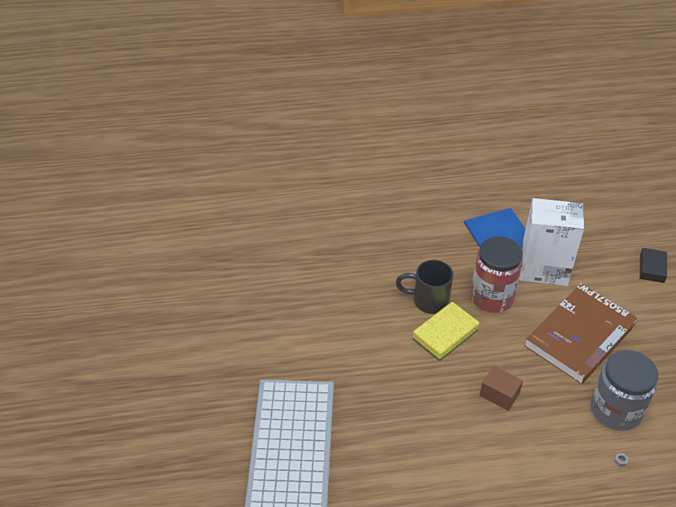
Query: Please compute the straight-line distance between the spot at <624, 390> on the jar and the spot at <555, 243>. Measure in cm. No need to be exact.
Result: 33 cm
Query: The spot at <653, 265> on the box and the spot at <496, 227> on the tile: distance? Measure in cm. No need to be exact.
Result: 31 cm
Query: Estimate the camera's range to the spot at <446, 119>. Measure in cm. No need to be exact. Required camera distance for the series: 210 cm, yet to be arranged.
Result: 209 cm
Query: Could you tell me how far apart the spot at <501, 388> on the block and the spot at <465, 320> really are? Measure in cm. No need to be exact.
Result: 17 cm
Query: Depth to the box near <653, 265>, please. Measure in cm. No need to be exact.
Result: 175 cm
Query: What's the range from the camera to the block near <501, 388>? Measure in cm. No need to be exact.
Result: 153 cm
